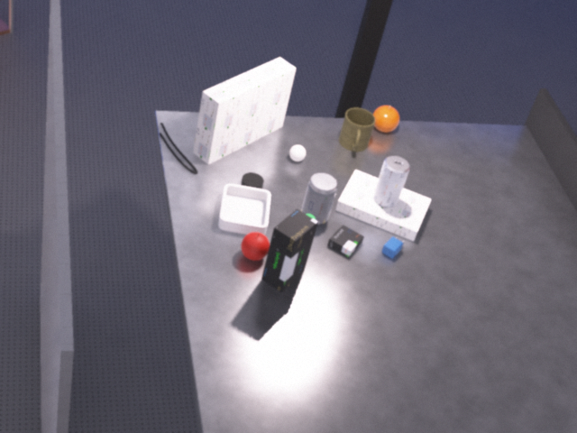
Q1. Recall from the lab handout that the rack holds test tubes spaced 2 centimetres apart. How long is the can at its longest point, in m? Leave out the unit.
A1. 0.13

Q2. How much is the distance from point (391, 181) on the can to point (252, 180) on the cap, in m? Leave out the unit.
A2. 0.35

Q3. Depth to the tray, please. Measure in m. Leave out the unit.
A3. 2.42

